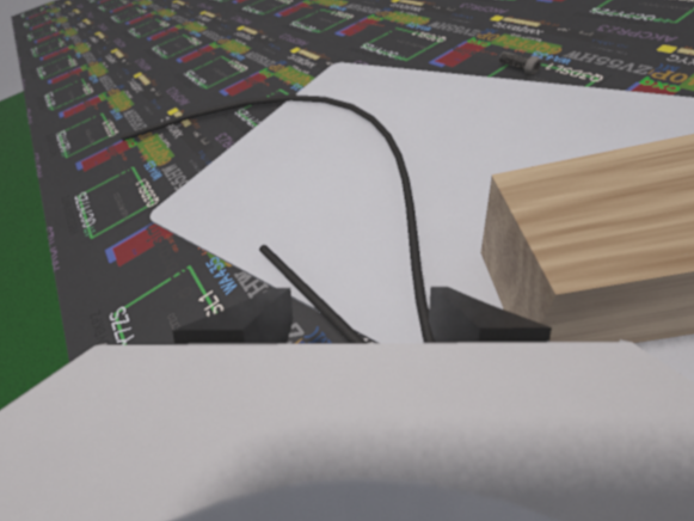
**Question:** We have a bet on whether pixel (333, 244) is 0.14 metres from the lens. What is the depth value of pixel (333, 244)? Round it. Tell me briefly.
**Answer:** Relative to the camera, pixel (333, 244) sits at a depth of 0.2 metres.

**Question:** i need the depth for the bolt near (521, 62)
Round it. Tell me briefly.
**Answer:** The bolt near (521, 62) is at a depth of 0.26 metres.

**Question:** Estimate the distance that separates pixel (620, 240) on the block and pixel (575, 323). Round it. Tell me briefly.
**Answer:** The 3D distance between pixel (620, 240) on the block and pixel (575, 323) comes to 0.03 metres.

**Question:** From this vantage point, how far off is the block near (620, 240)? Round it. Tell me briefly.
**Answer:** Relative to the camera, the block near (620, 240) sits at a depth of 0.1 metres.

